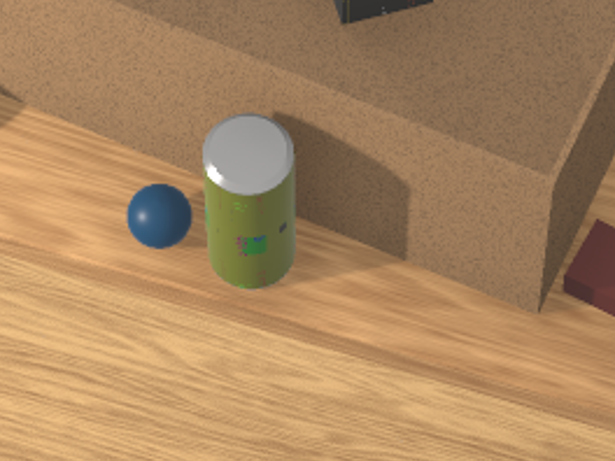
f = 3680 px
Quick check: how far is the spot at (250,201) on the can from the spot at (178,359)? Approx. 0.82 meters.
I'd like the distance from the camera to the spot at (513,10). Approx. 2.31 meters.
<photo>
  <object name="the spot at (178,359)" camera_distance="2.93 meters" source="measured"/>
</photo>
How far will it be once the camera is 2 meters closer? 0.93 meters.
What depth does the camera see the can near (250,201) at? Approx. 2.12 meters.
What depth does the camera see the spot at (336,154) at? Approx. 2.15 meters.
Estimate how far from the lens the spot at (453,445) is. Approx. 2.9 meters.
